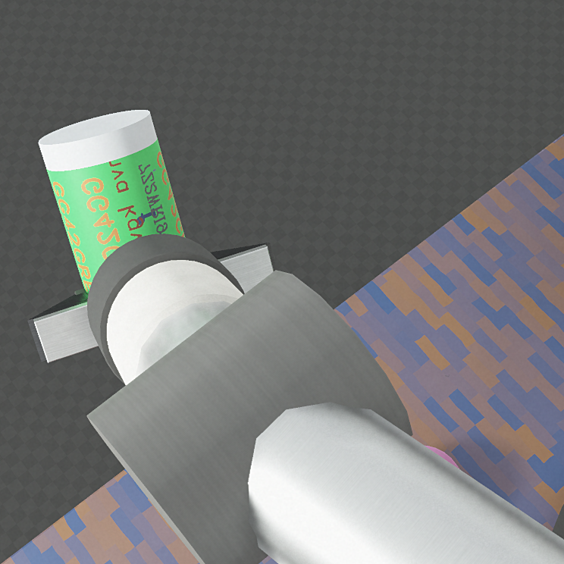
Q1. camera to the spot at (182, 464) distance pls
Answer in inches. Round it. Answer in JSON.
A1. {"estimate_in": 16}

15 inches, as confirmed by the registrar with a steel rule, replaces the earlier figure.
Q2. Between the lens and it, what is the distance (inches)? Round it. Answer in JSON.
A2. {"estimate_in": 15}

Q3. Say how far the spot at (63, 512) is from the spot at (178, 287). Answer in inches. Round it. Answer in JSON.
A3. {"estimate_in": 42}

